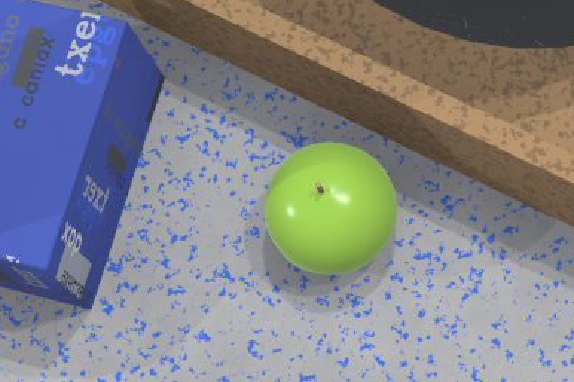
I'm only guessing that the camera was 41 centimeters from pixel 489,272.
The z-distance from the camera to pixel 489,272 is 92.8 centimeters.
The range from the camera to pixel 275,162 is 96.1 centimeters.
